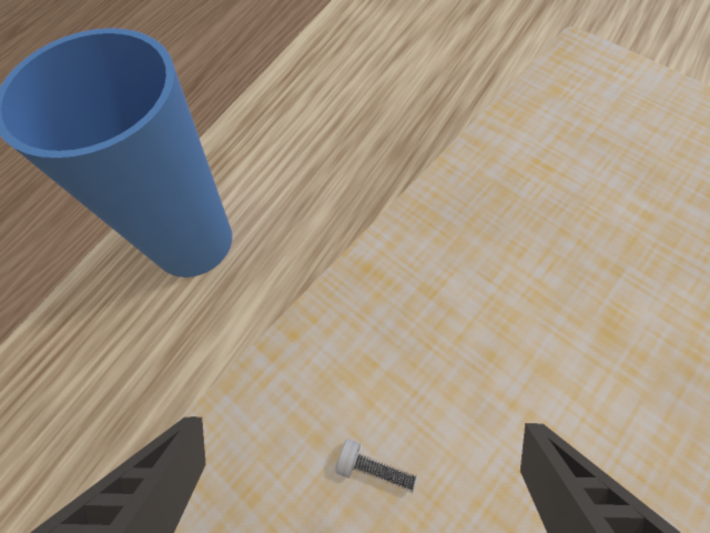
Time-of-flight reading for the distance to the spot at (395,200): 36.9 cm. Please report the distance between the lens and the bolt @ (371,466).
~27 cm.
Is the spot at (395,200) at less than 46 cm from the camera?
Yes.
